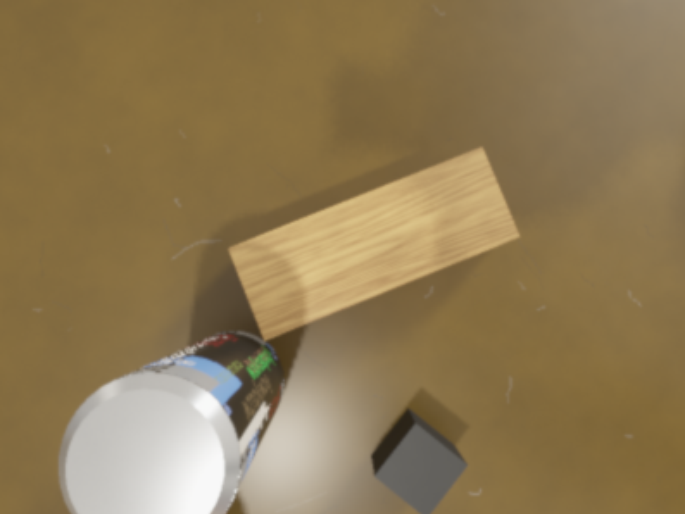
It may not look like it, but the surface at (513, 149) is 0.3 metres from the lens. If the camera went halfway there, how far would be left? It works out to 0.15 metres.
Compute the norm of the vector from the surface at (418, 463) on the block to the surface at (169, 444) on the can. 0.139 metres
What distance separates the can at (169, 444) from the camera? That's 0.162 metres.
